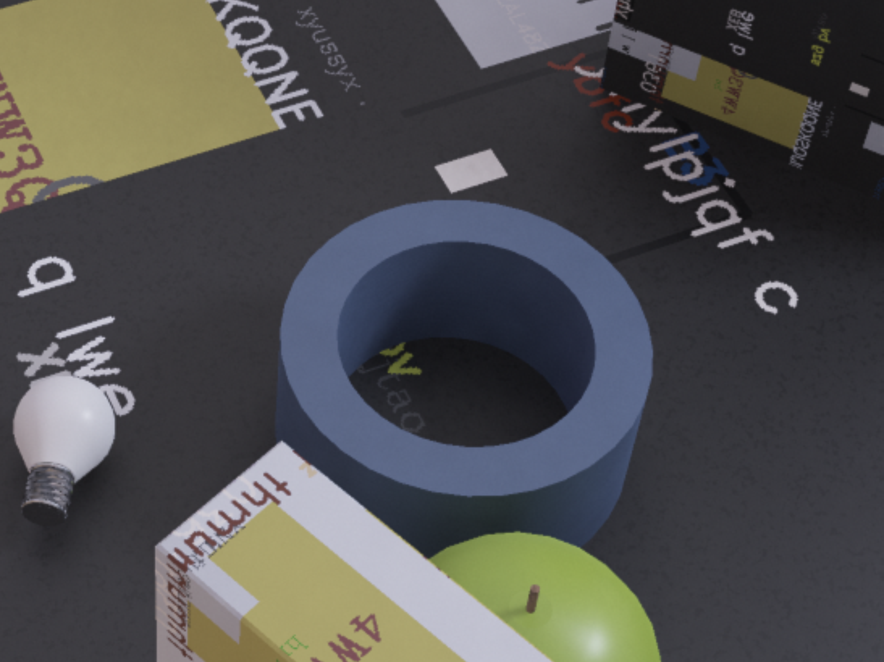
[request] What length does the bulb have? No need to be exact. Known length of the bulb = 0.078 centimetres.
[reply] It looks closer to 4 centimetres, so I'd double-check that 0.078 centimetres.
